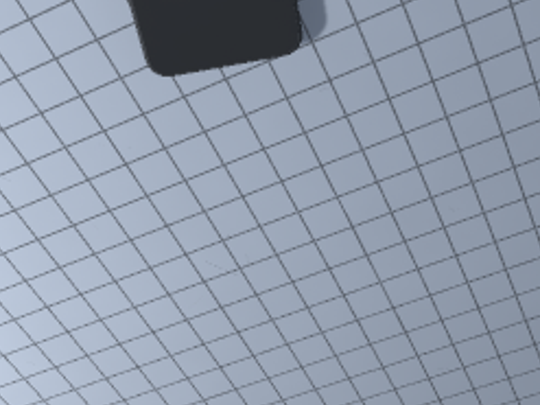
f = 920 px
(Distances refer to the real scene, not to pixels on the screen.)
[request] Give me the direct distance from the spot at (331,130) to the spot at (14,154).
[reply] 152mm.
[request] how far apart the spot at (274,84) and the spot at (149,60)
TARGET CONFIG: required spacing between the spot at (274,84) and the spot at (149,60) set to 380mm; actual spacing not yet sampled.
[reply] 59mm.
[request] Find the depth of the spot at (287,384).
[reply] 542mm.
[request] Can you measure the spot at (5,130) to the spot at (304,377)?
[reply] 228mm.
